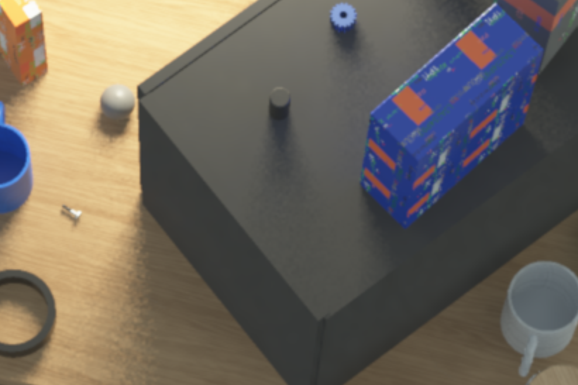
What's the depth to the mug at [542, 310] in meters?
3.66

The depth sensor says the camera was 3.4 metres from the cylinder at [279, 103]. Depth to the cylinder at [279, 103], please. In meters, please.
3.4

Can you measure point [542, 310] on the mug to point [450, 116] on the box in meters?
0.55

